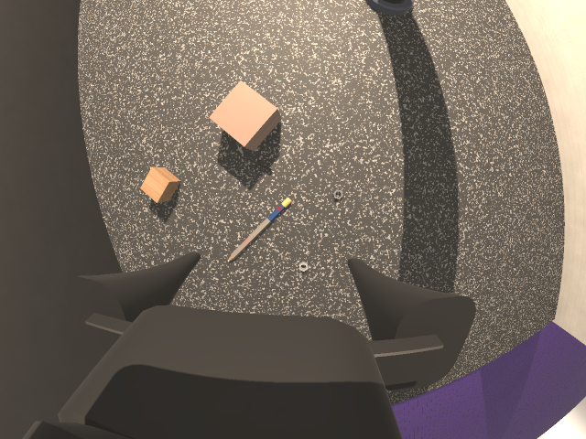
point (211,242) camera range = 39.4 centimeters.
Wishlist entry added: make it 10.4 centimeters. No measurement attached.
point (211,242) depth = 39.4 centimeters.
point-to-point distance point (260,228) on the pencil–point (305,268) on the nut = 9.3 centimeters.
